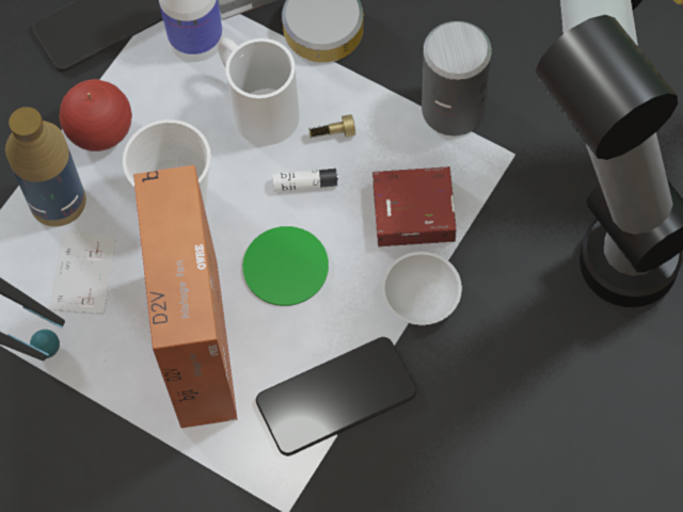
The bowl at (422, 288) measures 0.08 m across.
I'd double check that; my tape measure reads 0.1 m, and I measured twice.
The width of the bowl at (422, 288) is 0.1 m.
